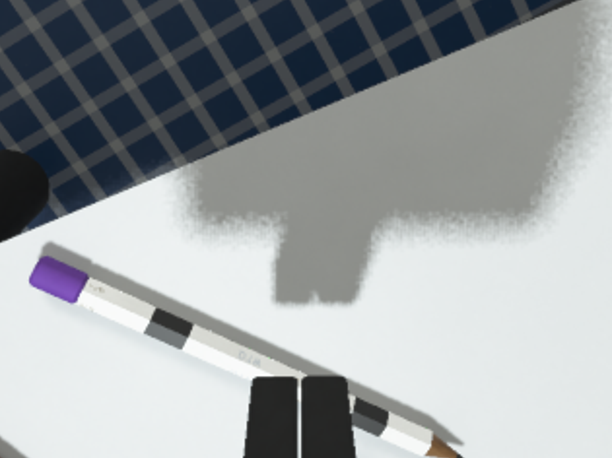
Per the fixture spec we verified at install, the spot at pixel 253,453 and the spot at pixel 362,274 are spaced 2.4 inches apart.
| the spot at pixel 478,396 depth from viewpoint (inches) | 7.6 |
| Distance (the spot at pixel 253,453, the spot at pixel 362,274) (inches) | 2.4 |
